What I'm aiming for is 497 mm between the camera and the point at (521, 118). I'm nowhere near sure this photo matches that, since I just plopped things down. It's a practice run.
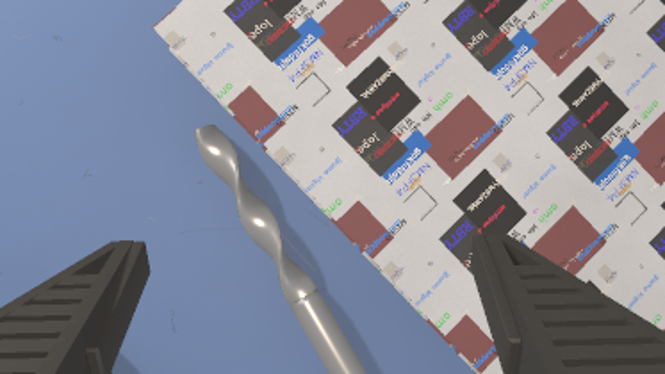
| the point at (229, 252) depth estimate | 247 mm |
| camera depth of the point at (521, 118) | 226 mm |
